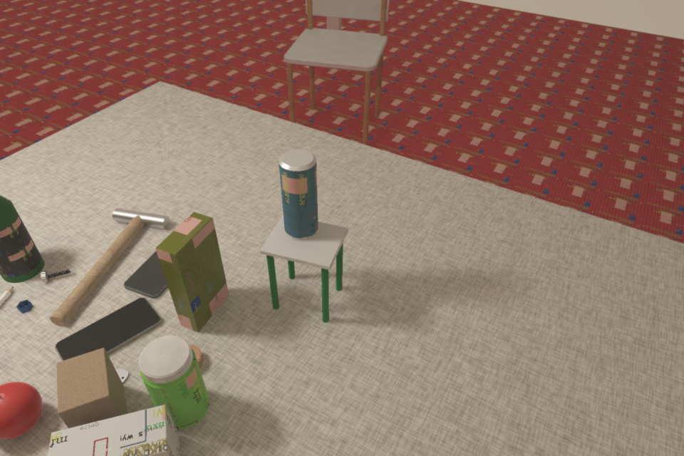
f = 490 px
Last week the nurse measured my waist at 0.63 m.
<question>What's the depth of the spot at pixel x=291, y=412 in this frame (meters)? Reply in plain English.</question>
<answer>The camera sees the spot at pixel x=291, y=412 at a depth of 0.691 m.</answer>
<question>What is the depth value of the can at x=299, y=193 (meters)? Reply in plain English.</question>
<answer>In camera coordinates, the can at x=299, y=193 has a depth of 0.696 m.</answer>
